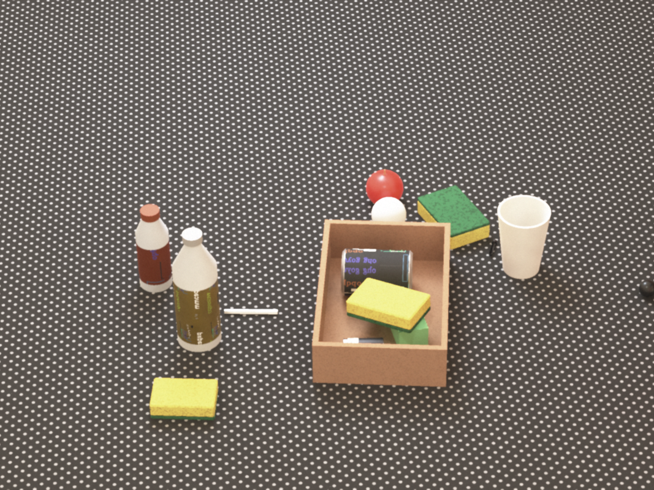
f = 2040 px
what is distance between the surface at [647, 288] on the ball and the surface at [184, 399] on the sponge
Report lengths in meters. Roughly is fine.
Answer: Approximately 0.8 m
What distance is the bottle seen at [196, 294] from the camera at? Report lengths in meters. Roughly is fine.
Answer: Approximately 3.1 m
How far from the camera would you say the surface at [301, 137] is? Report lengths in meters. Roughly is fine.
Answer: Approximately 3.6 m
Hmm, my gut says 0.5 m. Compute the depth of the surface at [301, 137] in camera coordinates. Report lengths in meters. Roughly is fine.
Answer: Approximately 3.6 m
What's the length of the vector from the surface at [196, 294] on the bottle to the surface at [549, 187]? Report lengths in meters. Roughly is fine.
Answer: Approximately 0.7 m
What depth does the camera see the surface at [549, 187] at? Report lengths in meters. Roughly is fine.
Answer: Approximately 3.4 m
